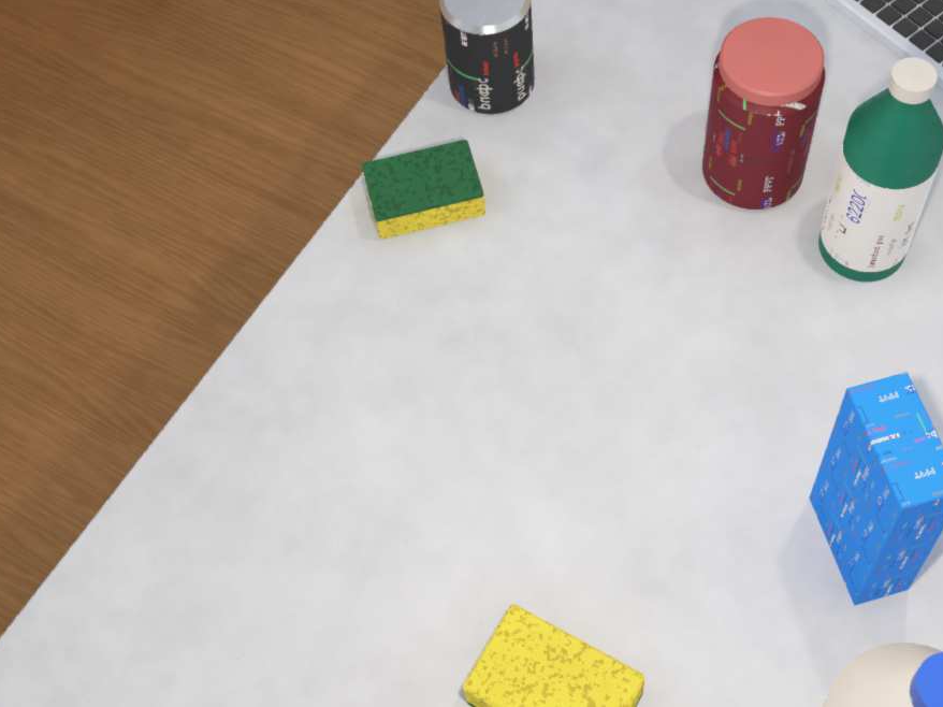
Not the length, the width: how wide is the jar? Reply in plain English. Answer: Something like 8cm.
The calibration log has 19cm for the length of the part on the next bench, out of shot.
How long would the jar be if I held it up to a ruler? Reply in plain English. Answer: 15.6cm.
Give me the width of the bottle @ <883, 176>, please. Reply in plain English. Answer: Maybe 6.7cm.
